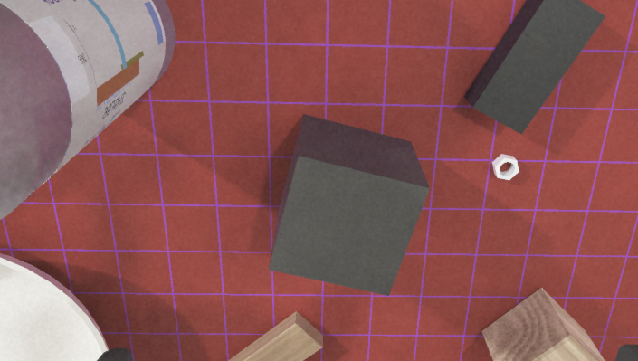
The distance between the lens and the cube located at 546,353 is 241 mm.
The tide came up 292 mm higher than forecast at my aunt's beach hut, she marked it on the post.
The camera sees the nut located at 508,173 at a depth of 243 mm.
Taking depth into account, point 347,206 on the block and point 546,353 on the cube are 119 mm apart.
